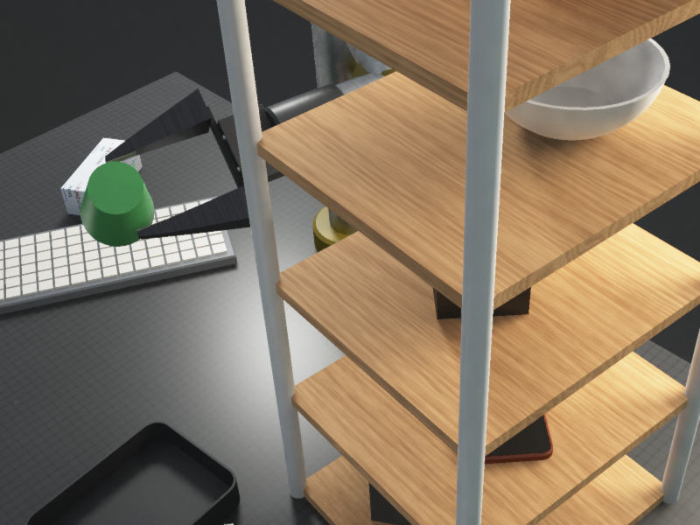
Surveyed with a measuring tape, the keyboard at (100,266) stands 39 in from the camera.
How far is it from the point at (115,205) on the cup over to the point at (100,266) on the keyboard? 11 in
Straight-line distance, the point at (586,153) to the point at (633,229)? 5.4 in
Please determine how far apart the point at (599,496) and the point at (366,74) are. 15 in
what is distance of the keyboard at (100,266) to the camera 39 in
